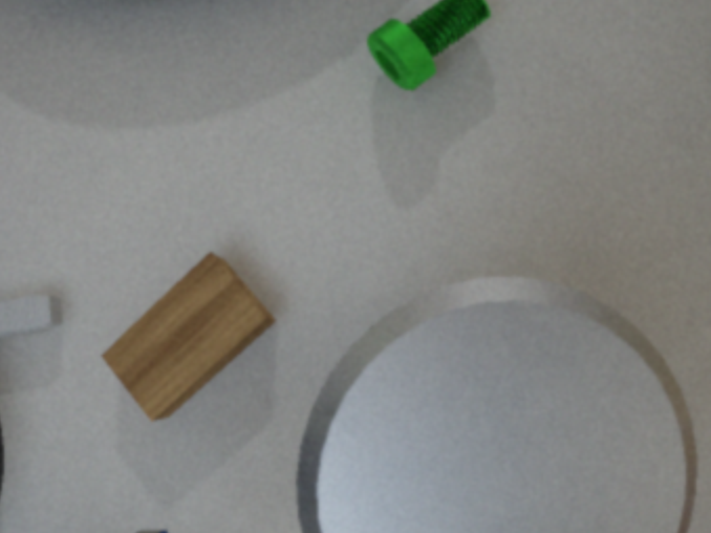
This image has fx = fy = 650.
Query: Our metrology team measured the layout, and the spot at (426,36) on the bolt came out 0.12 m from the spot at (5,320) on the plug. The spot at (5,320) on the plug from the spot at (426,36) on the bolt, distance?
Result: 0.12 m
